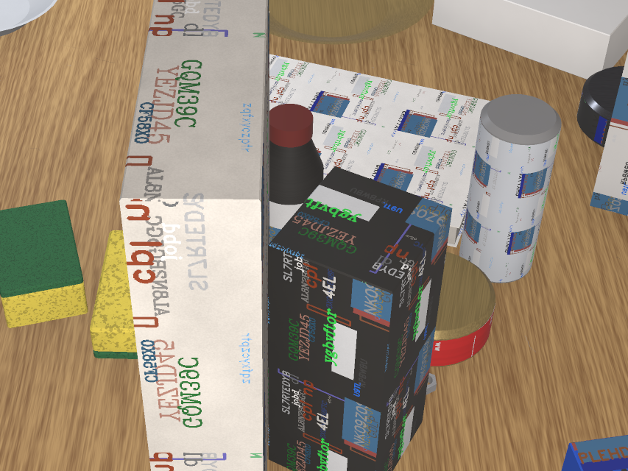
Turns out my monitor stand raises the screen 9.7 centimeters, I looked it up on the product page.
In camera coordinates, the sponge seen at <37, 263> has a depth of 78 centimeters.
